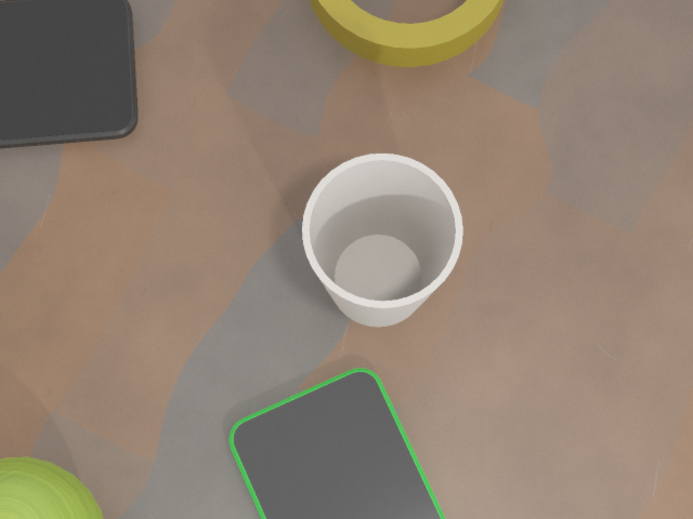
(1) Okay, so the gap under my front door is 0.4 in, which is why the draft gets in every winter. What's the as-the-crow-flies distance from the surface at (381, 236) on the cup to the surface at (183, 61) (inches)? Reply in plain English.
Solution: The segment joining the surface at (381, 236) on the cup and the surface at (183, 61) has a length of 5.2 in.
